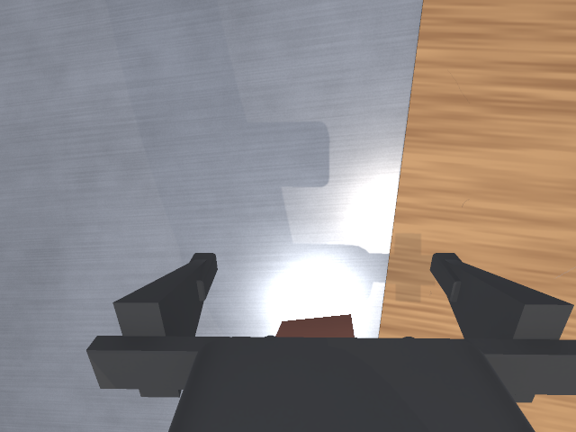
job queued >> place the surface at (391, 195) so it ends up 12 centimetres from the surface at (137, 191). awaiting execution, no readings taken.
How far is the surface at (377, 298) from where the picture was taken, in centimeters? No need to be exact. 17
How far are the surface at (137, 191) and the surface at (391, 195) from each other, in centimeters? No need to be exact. 15
